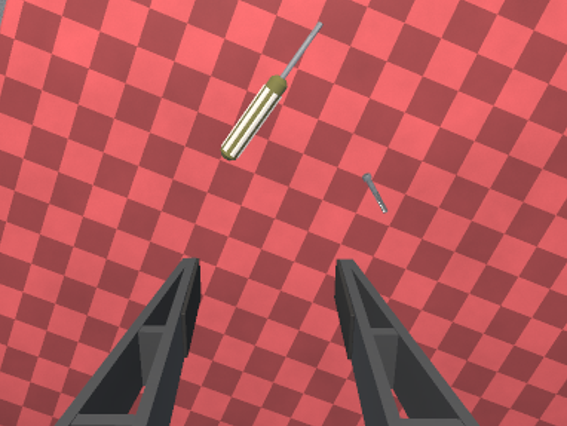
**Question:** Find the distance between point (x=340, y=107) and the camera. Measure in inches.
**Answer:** That's 13.6 inches.

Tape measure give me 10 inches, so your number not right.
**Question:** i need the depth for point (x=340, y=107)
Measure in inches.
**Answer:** Using the given value, 10 inches.

